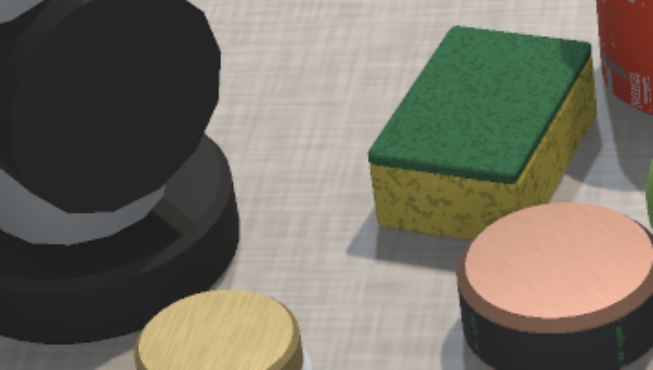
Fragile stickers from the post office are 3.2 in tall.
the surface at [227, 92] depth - 52.2 in
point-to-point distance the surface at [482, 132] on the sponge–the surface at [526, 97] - 1.2 in
